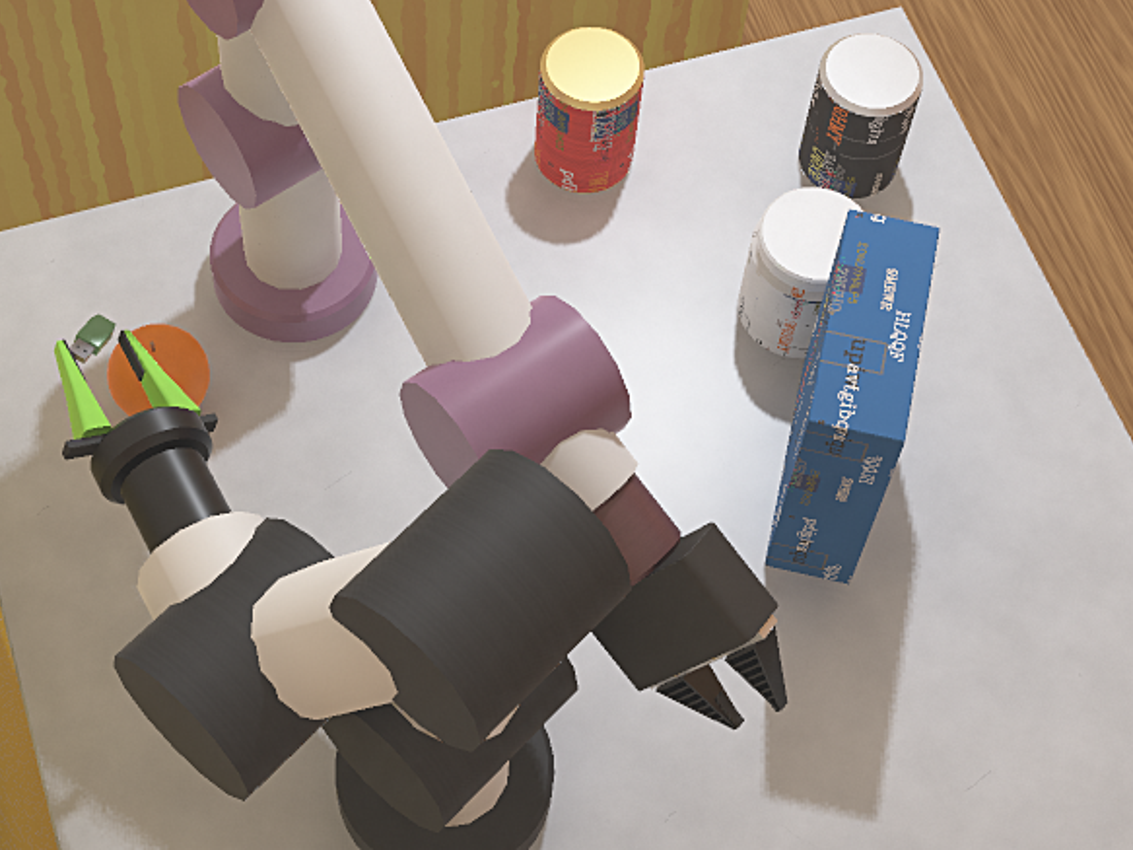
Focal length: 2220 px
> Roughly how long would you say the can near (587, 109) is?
Around 12 centimeters long.
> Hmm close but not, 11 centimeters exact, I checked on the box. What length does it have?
11 centimeters, as you mentioned.
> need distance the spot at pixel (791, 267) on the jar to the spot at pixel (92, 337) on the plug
I get 43 centimeters.
